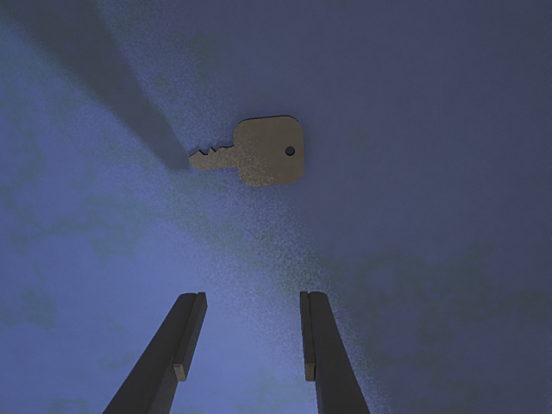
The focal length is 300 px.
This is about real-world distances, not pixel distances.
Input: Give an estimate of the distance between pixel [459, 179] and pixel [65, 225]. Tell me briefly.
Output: approx 17.6cm
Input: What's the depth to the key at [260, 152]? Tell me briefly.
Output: Looks like 12.1cm.
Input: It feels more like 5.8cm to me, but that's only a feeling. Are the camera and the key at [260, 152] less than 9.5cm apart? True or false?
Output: false
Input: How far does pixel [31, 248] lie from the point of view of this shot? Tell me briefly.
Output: Around 14.3cm.
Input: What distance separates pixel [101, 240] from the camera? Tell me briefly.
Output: The camera is 14.1cm from pixel [101, 240].
